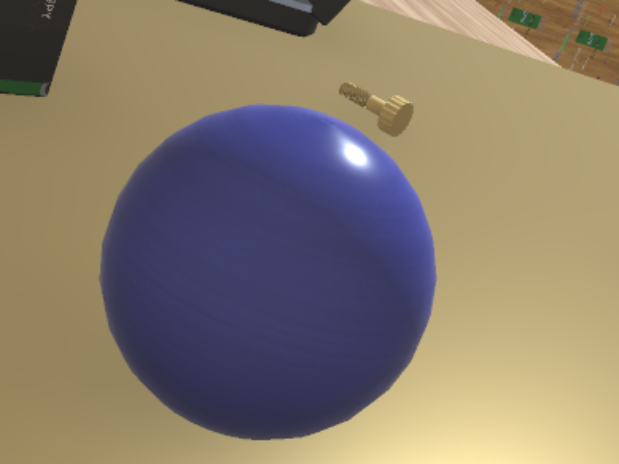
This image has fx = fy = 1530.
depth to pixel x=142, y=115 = 40.6 cm
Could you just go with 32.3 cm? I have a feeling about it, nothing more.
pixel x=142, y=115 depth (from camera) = 40.6 cm
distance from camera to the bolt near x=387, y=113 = 47 cm
